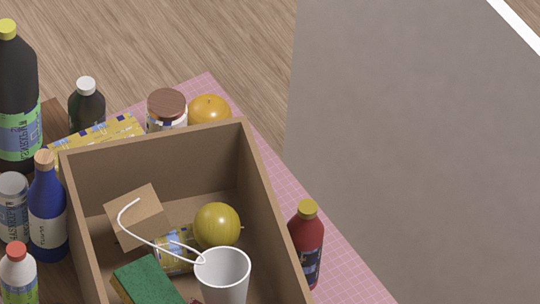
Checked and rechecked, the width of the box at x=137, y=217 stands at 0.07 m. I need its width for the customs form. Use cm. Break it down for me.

Actual size ≈ 7.0 cm (your figure)
Answer: 7.0 cm
